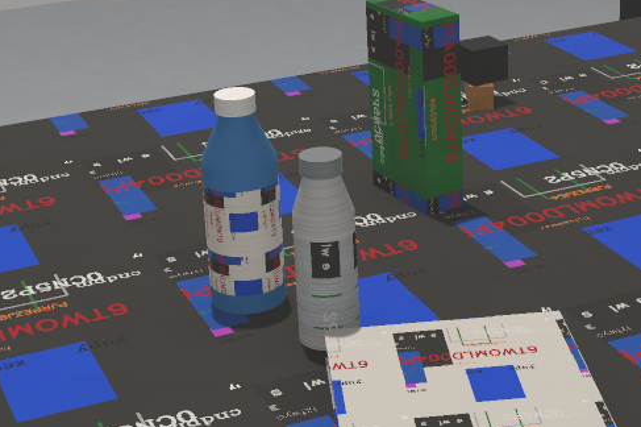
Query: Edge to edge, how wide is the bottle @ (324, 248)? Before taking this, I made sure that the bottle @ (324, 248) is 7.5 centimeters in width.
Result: From what you told me, 7.5 centimeters.
